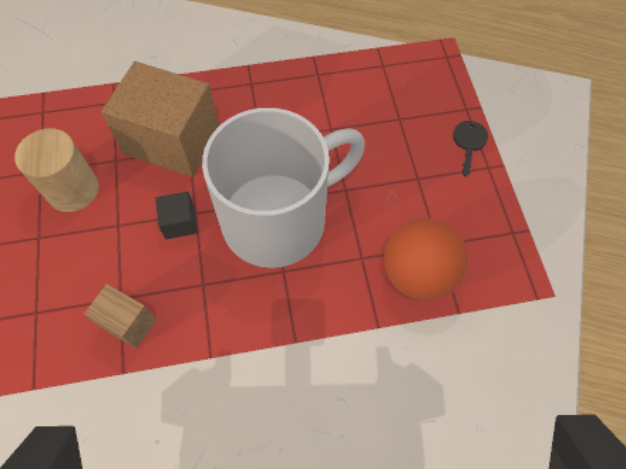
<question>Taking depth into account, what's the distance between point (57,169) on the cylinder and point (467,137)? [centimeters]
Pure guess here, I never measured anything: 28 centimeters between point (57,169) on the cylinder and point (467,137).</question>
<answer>The distance is about 31.6 centimeters.</answer>
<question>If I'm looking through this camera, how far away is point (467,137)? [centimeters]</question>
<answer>Roughly 45.7 centimeters.</answer>
